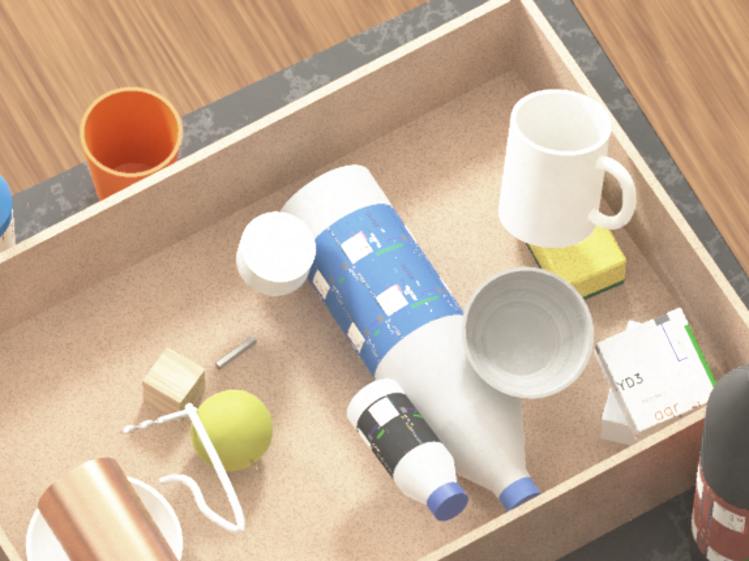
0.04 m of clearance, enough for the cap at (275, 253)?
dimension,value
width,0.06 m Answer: No.
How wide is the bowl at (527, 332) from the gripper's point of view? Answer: 0.1 m.
